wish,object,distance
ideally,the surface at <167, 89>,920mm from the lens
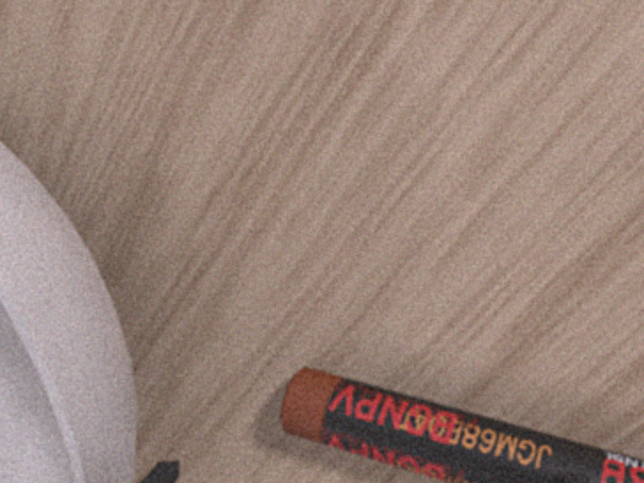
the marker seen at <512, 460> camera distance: 158mm
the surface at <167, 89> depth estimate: 180mm
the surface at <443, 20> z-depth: 144mm
